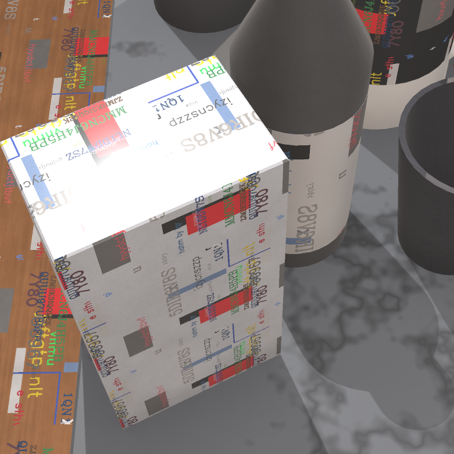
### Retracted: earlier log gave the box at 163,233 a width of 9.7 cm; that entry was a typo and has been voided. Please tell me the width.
9.1 cm

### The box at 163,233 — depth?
29.3 cm

